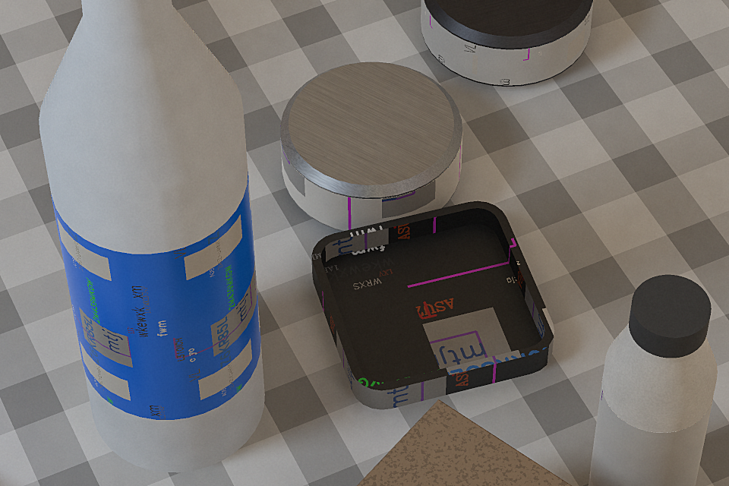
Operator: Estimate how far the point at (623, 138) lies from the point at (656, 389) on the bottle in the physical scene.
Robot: ~9.5 in.
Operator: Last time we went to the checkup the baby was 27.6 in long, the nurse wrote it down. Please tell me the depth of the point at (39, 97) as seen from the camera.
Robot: ~42 in.
